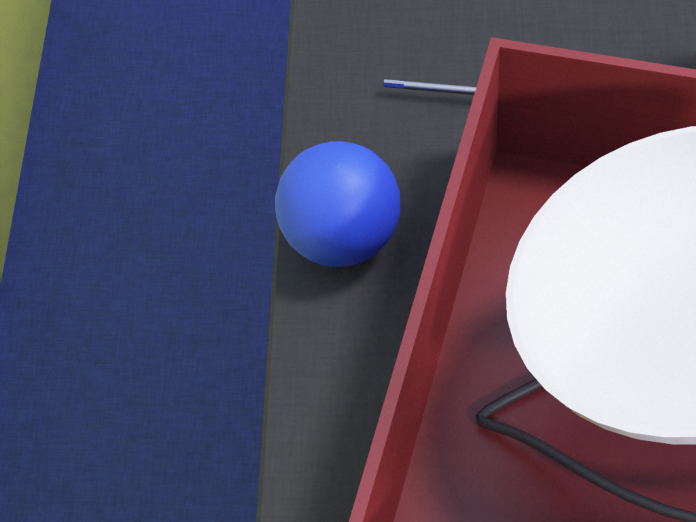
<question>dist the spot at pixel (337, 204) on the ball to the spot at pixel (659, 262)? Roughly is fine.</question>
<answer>Around 14 centimetres</answer>
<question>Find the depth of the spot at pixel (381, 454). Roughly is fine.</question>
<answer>Around 67 centimetres</answer>
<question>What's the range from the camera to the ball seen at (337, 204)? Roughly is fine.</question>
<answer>Around 78 centimetres</answer>
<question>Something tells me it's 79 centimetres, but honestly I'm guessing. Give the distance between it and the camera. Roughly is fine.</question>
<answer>Around 78 centimetres</answer>
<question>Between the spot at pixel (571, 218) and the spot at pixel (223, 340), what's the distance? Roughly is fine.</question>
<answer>Around 95 centimetres</answer>
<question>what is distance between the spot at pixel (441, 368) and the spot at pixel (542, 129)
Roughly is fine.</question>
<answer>Around 13 centimetres</answer>
